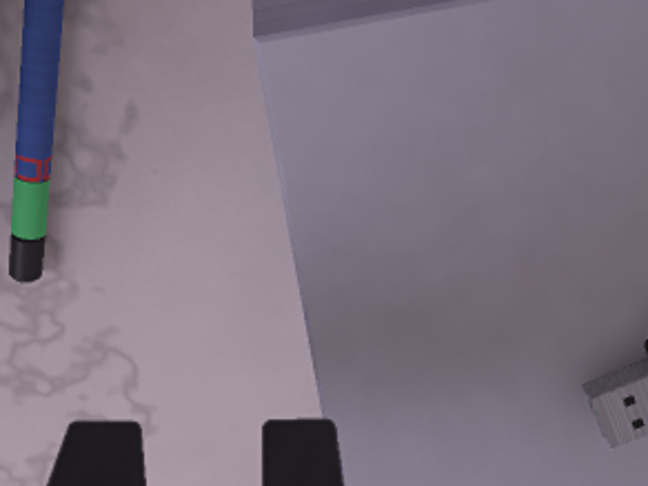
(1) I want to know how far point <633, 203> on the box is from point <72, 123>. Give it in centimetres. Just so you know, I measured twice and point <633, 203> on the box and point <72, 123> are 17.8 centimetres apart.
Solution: 17.8 centimetres
